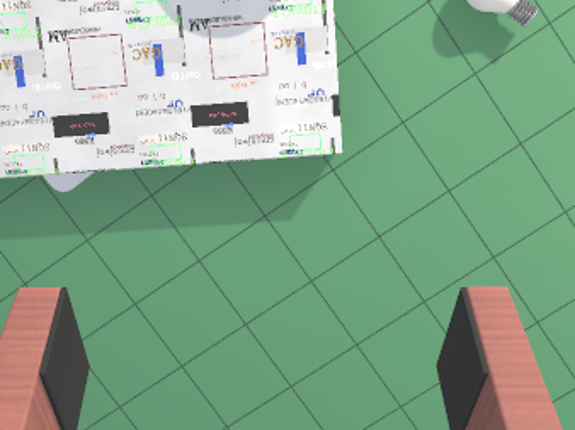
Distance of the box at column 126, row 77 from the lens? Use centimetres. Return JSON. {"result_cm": 41.4}
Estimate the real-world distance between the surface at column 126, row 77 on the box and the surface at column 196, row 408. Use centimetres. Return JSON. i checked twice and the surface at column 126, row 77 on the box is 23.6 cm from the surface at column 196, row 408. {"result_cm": 23.6}
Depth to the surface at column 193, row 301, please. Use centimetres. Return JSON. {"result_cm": 47.9}
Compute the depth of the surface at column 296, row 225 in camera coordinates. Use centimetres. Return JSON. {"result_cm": 46.7}
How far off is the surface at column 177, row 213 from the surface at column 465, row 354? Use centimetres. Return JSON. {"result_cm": 37}
